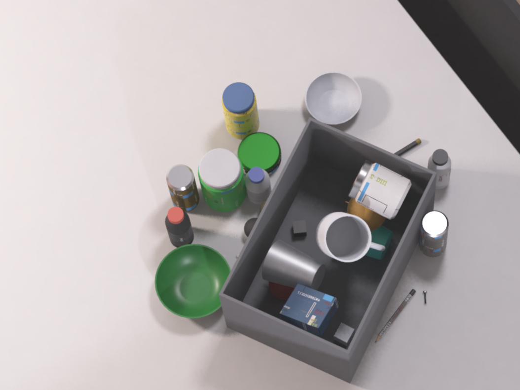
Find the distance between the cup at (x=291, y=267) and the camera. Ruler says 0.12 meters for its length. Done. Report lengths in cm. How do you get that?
Actual span = 12.0 cm (your figure)
Opposite edges: (265, 257), (323, 276)
Apparent span = sqrt((323 - 265)^2 + (276 - 257)^2) = 61 px
Focal length ≈ 2070 px
Depth = focal length * actual span / apparent span = 2070 * 12.0 / 61 = 407.2 cm
